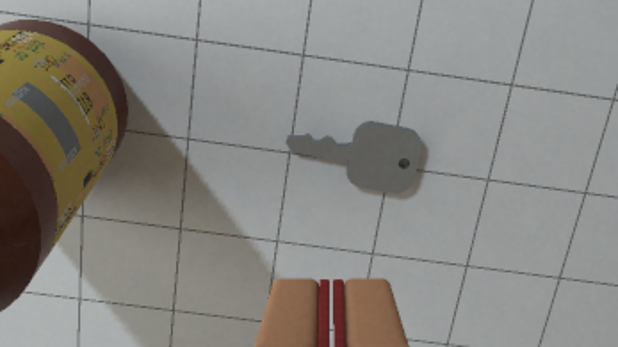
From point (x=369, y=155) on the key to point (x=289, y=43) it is 48 mm.
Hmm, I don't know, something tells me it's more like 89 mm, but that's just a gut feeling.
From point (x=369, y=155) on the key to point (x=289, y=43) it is 48 mm.
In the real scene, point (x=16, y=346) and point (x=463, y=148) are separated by 188 mm, point to point.
